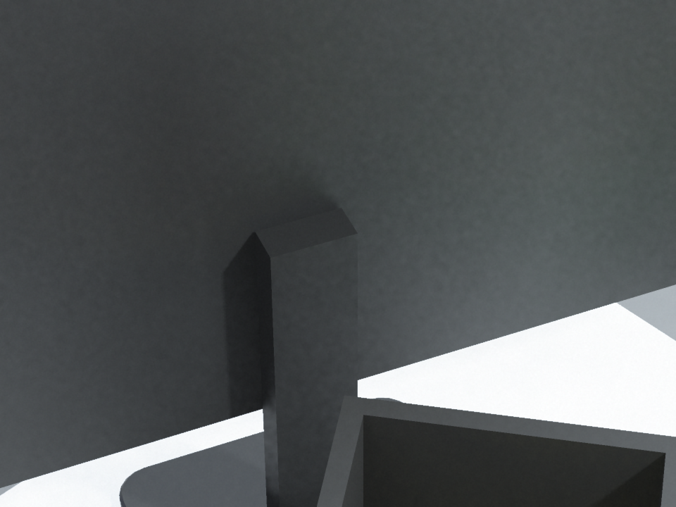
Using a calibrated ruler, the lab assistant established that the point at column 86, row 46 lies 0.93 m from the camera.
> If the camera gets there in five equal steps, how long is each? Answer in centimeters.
18.6
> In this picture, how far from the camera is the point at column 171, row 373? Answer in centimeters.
107.8
